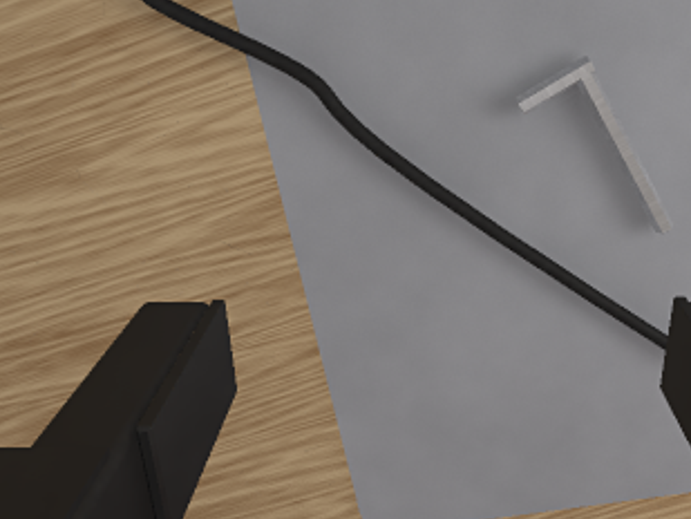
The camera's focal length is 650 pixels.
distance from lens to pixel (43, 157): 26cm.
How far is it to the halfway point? 13cm
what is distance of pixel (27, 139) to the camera ~25.8cm
